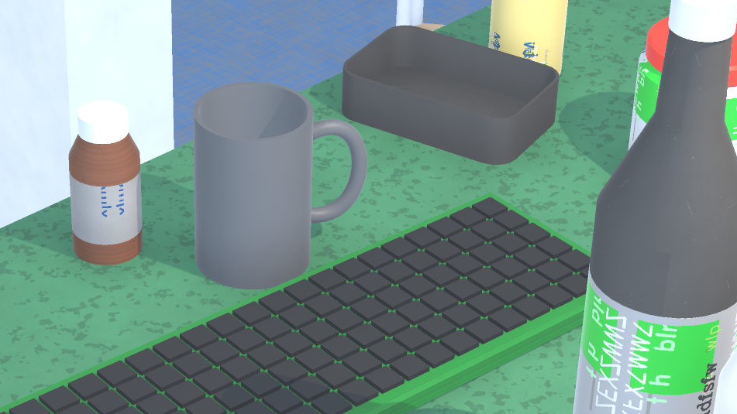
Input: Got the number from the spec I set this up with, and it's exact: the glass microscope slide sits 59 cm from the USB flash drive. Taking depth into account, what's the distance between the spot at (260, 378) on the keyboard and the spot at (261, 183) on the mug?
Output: Estimated: 12.6 cm.
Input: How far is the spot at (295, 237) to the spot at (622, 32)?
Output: Just about 41.6 cm.
